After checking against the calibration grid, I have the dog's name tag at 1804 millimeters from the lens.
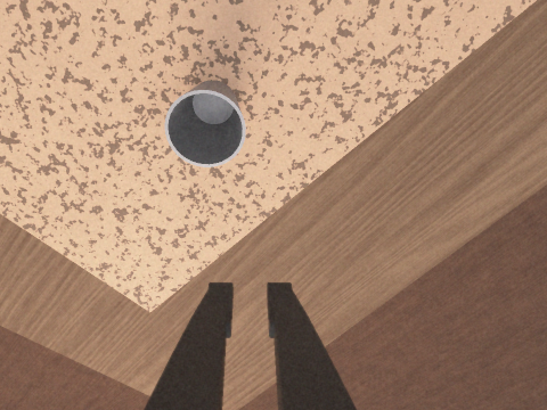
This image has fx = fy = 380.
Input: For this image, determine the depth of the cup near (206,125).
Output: 403 millimeters.
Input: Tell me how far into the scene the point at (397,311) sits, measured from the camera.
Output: 1586 millimeters.
